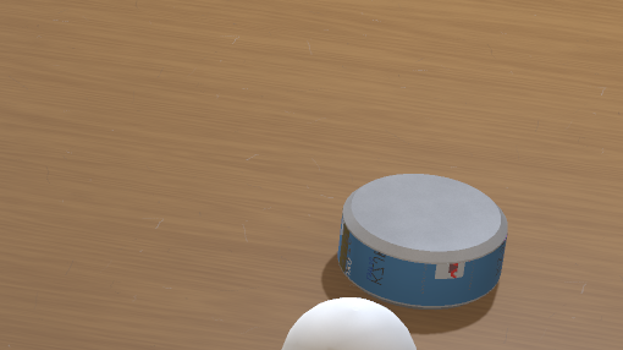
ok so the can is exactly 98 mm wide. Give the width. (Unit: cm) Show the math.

Actual size = 9.8 cm (as stated)
So the width is 9.8 cm.
